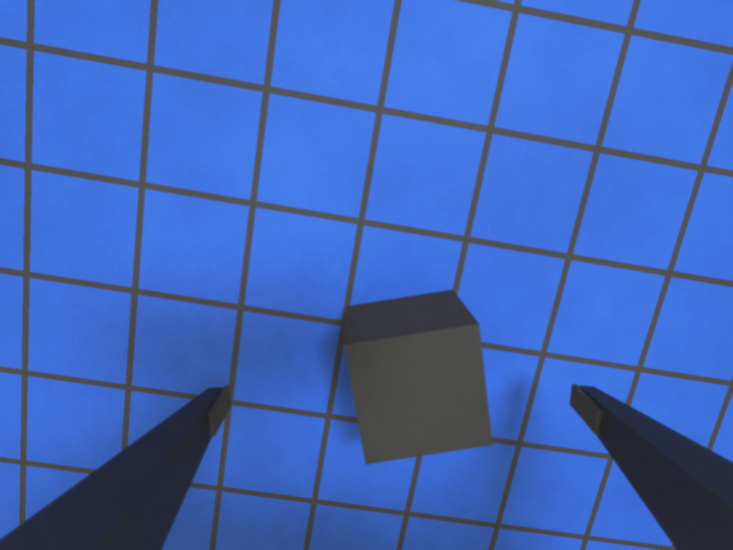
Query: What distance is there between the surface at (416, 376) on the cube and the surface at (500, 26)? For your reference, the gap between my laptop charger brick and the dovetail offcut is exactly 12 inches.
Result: 4 inches
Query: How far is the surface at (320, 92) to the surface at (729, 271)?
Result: 5.6 inches
